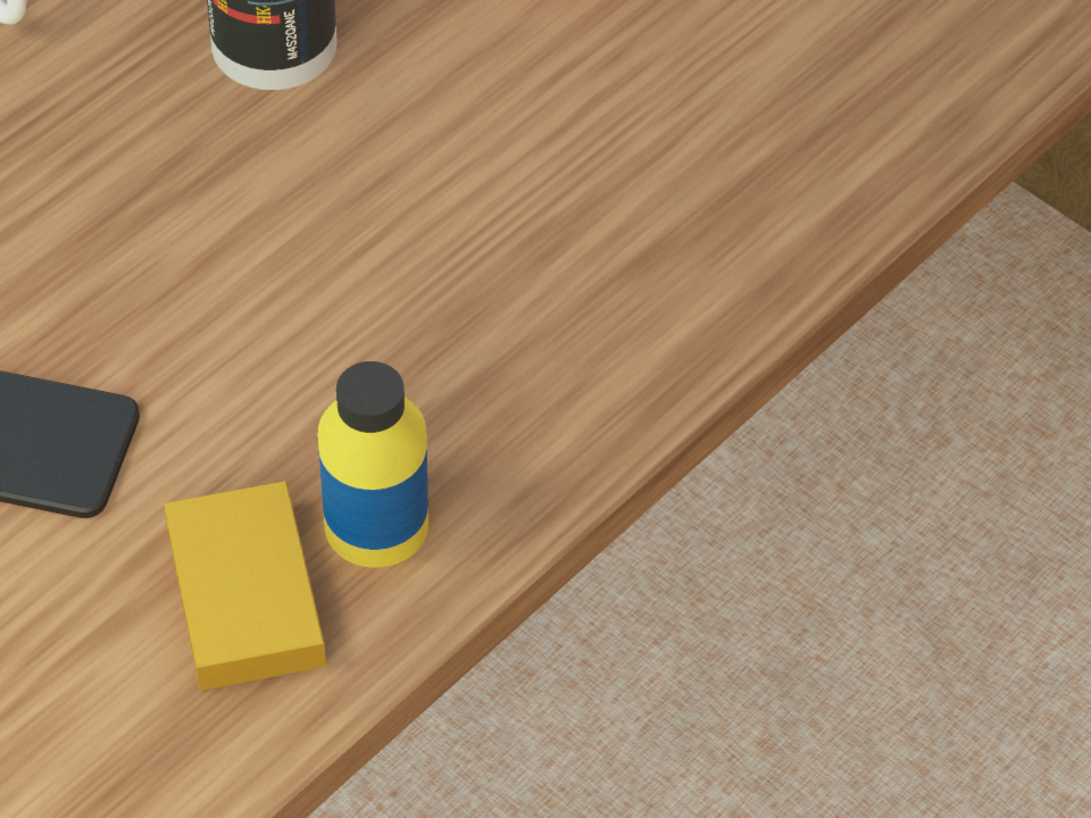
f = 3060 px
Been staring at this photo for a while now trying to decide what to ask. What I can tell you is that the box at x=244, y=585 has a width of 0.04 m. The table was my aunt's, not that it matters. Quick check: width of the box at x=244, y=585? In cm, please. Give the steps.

Real span = 4.0 cm (from the question)
So the width is 4.0 cm.
